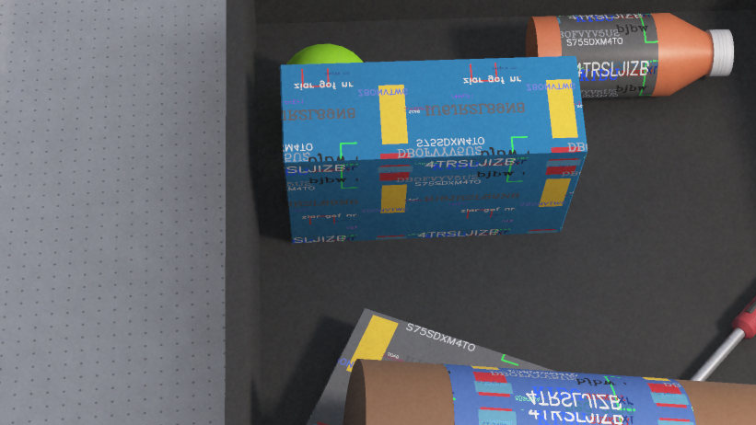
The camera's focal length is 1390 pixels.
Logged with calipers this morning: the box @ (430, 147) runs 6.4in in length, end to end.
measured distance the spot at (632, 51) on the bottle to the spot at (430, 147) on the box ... 7.6in
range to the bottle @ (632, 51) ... 34in
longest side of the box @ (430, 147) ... 6.4in
